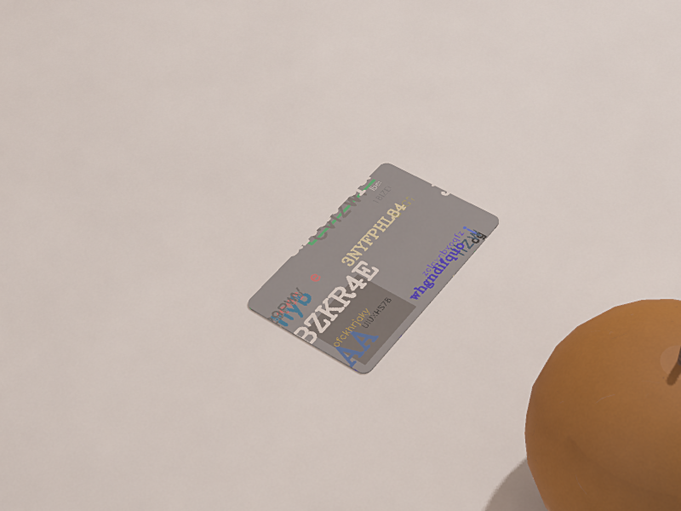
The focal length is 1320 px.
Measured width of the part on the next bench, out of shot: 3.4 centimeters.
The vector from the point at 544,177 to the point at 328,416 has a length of 13.3 centimeters.
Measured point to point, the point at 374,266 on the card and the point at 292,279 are 3 centimeters apart.
